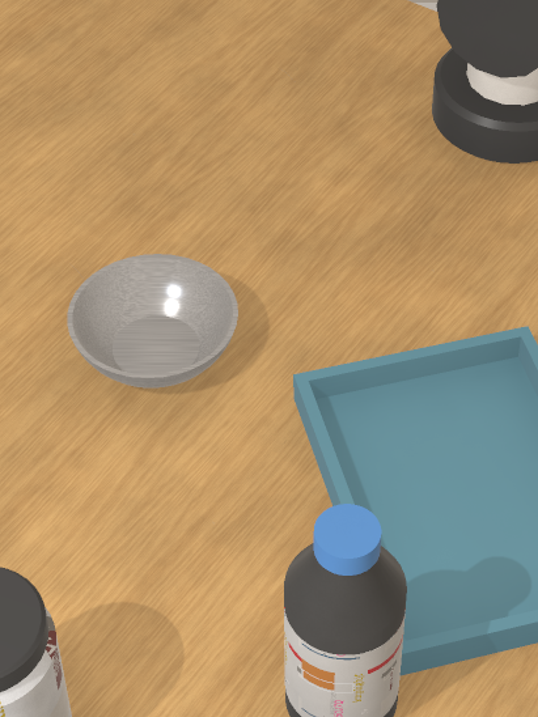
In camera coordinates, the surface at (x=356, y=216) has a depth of 109.5 centimetres.
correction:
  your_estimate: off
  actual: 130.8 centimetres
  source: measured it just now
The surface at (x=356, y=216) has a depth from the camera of 130.8 centimetres.
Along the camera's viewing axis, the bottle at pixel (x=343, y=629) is 91.6 centimetres out.
